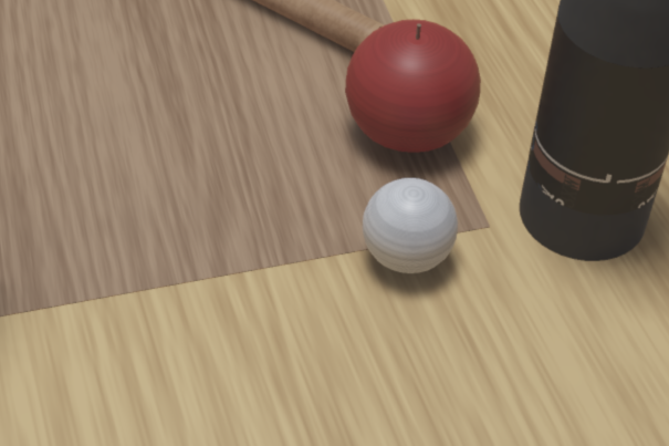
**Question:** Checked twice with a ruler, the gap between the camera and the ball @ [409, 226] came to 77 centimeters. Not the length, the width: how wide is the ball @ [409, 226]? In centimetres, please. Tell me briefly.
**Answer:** The true width of the ball @ [409, 226] is 5.5 centimetres.

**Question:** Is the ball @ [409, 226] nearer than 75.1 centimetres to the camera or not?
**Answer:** No.

